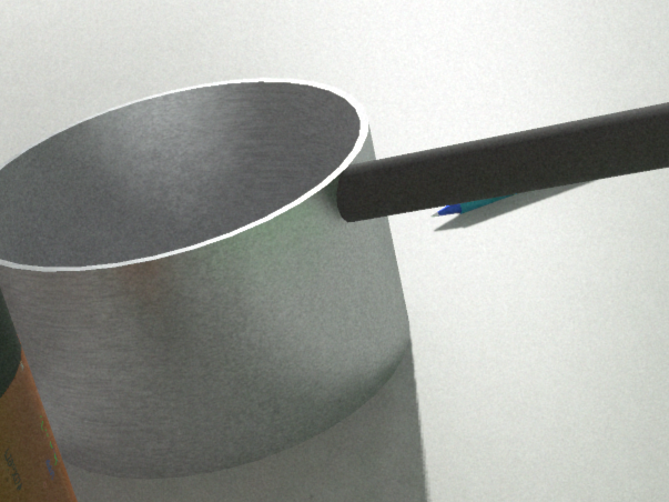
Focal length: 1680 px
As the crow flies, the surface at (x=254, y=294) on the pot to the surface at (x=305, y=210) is 4 cm.
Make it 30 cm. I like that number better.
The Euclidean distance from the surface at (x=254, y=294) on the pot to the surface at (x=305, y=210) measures 4 cm.
